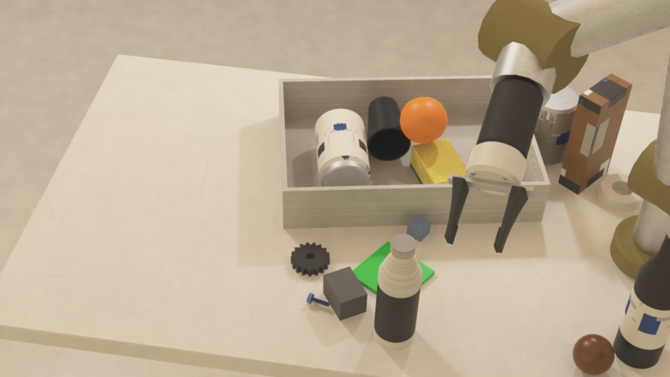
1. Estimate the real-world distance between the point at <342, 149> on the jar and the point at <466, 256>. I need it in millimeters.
The distance from the point at <342, 149> on the jar to the point at <466, 256> is 237 mm.
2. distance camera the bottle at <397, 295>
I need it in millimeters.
The scene depth at the bottle at <397, 295> is 1193 mm.
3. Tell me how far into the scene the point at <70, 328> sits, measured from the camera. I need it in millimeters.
The point at <70, 328> is at a depth of 1277 mm.
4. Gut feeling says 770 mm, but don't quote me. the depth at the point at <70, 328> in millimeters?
The point at <70, 328> is at a depth of 1277 mm.
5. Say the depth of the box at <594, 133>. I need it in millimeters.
The range from the camera to the box at <594, 133> is 1405 mm.
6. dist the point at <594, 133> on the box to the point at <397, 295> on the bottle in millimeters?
The straight-line distance between the point at <594, 133> on the box and the point at <397, 295> on the bottle is 419 mm.
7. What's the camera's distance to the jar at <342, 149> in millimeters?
The z-distance from the camera to the jar at <342, 149> is 1431 mm.
